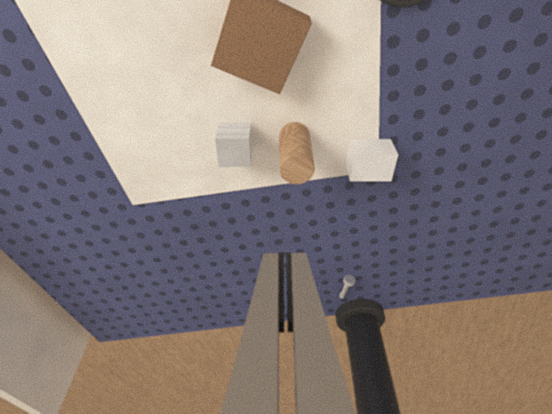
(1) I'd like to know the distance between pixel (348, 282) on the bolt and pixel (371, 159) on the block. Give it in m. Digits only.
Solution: 0.25
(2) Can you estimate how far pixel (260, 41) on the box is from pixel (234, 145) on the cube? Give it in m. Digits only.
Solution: 0.11
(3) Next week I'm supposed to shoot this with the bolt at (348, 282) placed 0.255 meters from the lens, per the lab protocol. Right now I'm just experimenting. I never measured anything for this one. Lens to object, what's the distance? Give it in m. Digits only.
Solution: 0.577
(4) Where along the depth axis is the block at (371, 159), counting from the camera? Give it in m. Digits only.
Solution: 0.401
